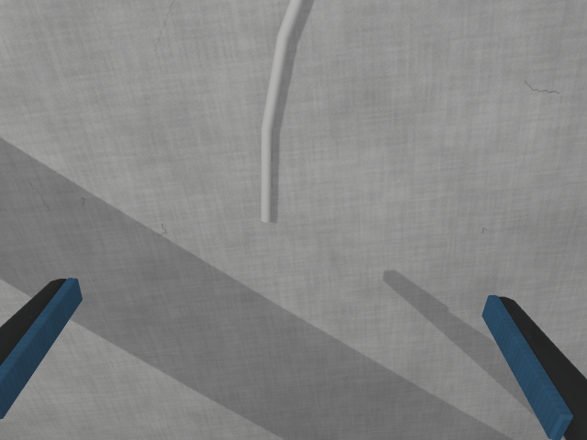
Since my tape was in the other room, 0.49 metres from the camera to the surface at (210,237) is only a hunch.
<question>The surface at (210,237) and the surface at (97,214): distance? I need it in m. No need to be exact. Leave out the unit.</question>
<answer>0.05</answer>
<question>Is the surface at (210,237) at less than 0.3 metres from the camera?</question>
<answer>yes</answer>
